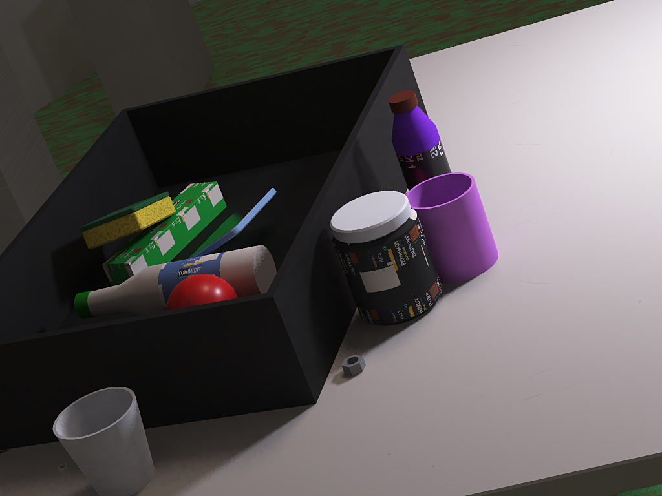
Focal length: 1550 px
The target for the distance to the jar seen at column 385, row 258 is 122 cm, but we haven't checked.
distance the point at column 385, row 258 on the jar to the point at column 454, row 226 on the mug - 9 cm
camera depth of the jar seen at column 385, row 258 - 150 cm
